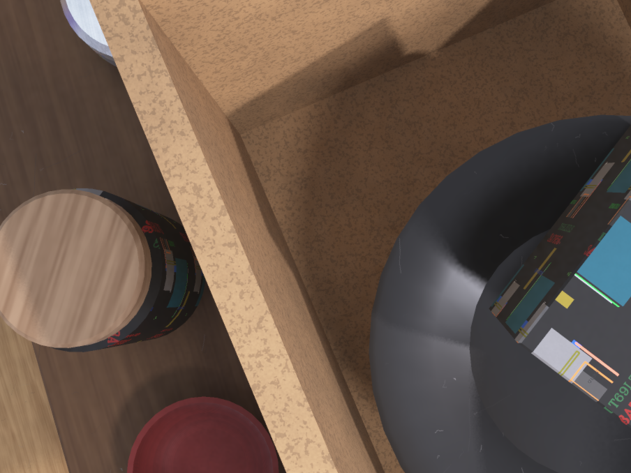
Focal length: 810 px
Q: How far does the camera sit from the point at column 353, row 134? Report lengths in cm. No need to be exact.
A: 47cm
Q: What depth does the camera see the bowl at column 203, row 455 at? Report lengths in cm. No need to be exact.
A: 46cm
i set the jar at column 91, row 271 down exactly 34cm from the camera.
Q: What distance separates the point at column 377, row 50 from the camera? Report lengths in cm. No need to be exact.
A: 41cm
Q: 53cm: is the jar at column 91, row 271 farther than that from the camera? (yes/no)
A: no
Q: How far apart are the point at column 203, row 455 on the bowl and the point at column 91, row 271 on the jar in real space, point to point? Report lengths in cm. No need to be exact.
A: 16cm
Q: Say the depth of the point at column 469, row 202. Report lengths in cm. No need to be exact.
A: 35cm
